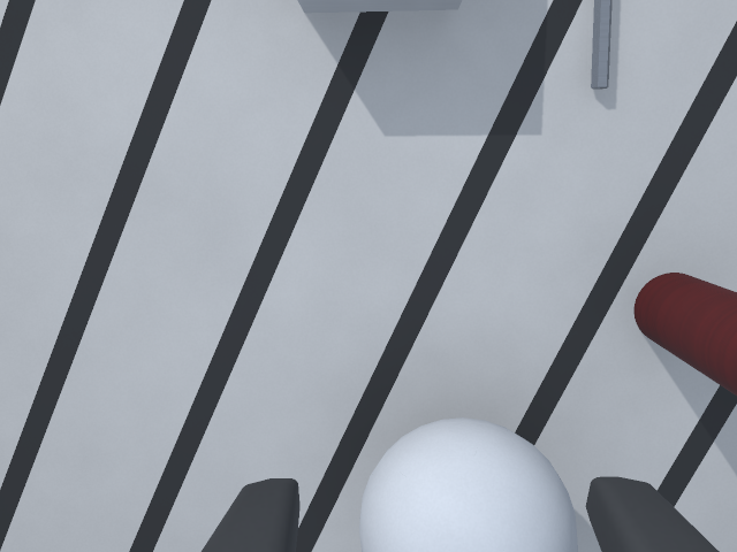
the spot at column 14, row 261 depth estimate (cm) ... 23
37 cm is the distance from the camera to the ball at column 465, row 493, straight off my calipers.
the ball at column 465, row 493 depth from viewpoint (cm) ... 37
